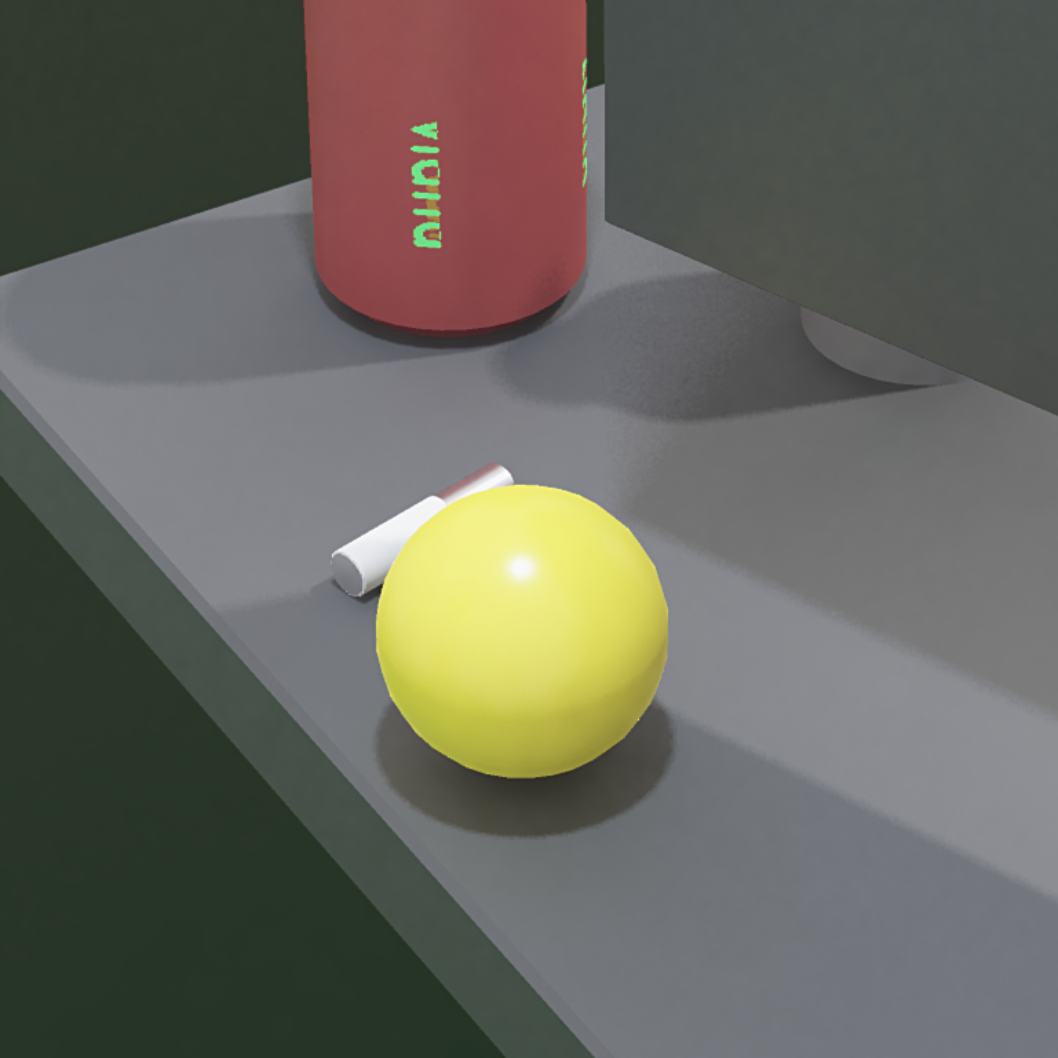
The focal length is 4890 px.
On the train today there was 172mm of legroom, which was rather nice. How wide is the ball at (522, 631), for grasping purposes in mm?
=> 56mm
